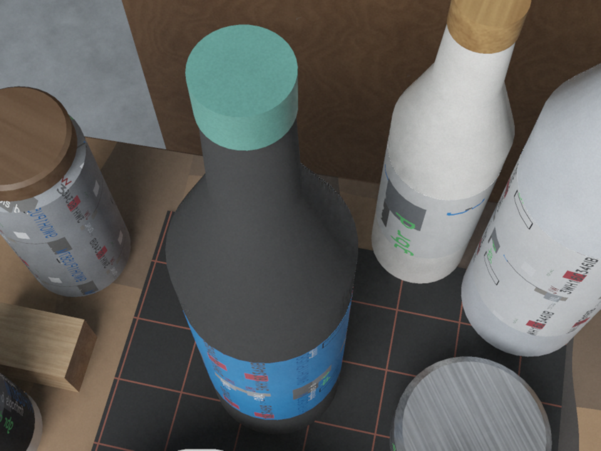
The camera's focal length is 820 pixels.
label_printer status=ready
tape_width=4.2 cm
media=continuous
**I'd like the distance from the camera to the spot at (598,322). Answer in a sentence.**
Seen from the camera, the spot at (598,322) lies at a depth of 50.5 cm.

